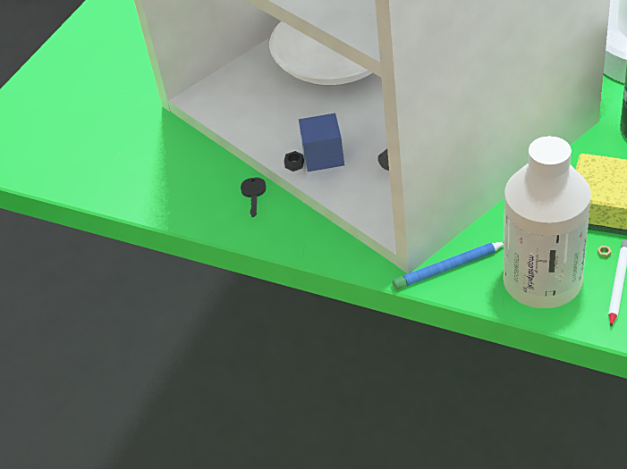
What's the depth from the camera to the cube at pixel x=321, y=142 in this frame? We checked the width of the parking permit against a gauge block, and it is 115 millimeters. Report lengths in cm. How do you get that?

Physical span ≈ 3.4 cm
Edge pixels: (302, 145), (341, 139)
Span in the image = √((341 - 302)² + (145 - 139)²) = 39 px
Focal length ≈ 1140 px
Depth = focal length × physical span / span in the image = 1140 × 3.4 / 39 = 99.4 cm
